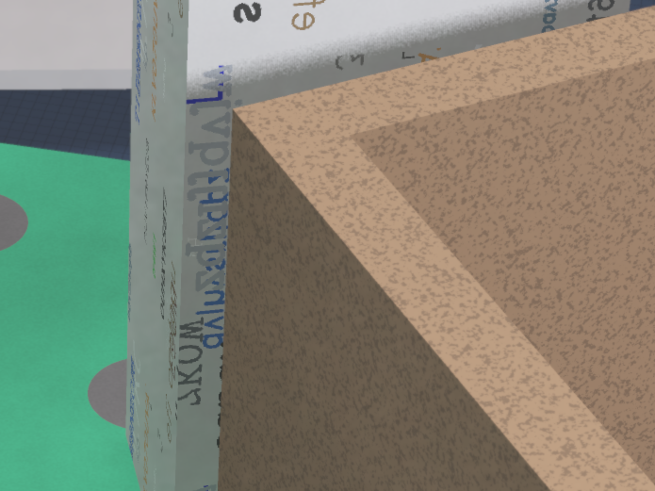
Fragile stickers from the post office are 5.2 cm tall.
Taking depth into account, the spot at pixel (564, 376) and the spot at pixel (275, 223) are 7.6 cm apart.
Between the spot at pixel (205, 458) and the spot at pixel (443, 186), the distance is 20.7 cm.
